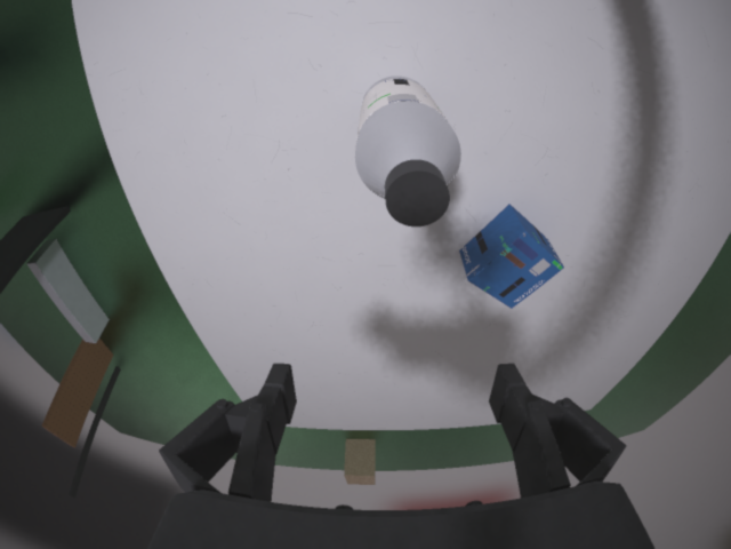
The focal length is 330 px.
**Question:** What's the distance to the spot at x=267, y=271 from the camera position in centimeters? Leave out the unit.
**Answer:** 40

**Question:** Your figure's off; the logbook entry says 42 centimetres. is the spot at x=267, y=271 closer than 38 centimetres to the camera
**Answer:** no

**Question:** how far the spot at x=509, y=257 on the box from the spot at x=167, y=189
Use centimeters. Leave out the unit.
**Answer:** 39

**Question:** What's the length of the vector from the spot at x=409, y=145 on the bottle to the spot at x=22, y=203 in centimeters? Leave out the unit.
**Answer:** 244

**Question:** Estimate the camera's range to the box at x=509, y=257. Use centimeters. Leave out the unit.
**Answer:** 33

